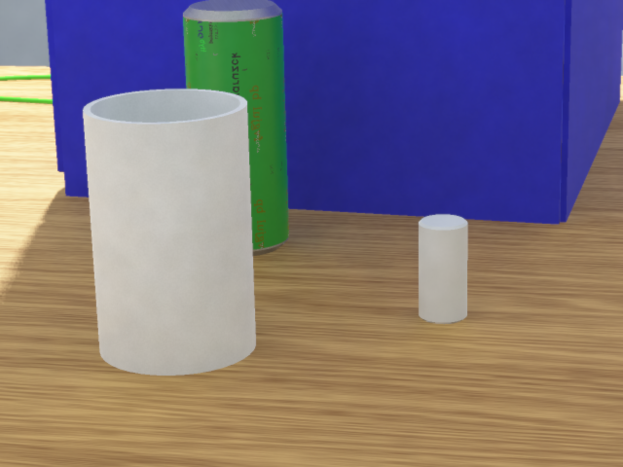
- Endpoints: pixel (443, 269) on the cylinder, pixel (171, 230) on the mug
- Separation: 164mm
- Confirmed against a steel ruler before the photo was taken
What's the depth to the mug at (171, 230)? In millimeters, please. roughly 774mm
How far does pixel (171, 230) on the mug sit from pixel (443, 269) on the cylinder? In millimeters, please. 164mm
